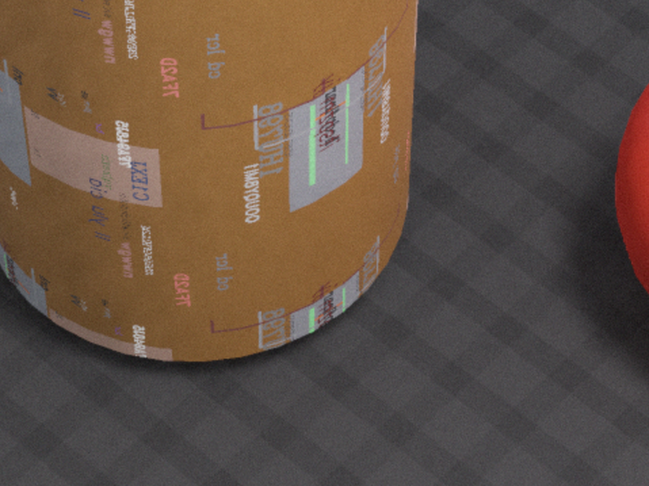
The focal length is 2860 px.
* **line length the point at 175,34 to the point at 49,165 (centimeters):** 5
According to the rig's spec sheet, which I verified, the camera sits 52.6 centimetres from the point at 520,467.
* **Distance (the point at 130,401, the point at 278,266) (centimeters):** 4.3
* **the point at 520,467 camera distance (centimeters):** 52.6
